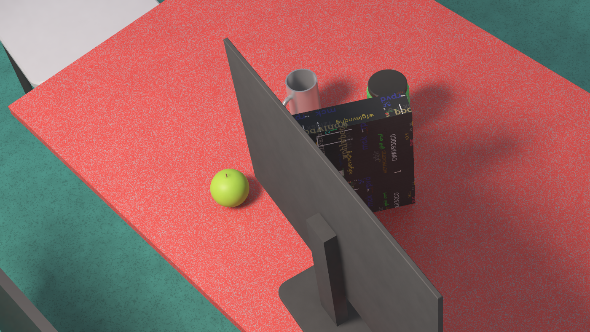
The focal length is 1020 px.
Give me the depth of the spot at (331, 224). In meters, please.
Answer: 1.63
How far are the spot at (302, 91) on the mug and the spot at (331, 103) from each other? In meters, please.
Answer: 0.14
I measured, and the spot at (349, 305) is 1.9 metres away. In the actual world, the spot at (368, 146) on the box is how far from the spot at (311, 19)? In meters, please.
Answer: 0.62
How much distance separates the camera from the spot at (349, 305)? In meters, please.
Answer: 1.9
